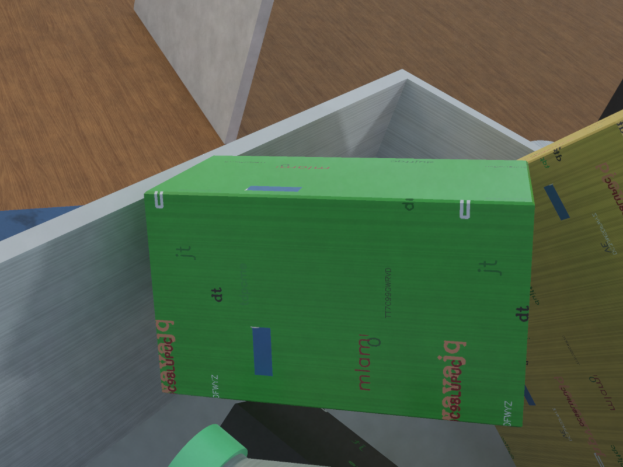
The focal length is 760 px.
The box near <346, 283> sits 249 mm from the camera.
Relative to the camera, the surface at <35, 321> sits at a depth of 271 mm.
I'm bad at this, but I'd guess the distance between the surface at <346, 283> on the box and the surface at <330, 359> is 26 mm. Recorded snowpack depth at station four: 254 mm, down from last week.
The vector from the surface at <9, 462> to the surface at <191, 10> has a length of 1842 mm.
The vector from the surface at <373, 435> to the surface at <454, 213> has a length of 246 mm.
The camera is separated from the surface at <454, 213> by 235 mm.
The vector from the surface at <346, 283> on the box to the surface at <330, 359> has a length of 28 mm.
